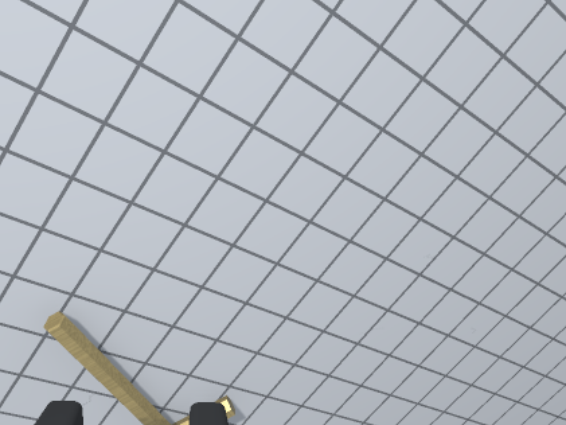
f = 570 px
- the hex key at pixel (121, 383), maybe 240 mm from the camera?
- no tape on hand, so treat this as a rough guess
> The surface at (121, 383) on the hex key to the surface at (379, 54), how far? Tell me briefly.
Around 131 mm, point to point.
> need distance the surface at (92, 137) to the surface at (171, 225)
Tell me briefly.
Around 36 mm, point to point.
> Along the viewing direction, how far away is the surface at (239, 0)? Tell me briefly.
The camera is 135 mm from the surface at (239, 0).
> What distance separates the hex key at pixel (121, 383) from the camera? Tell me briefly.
Around 184 mm.
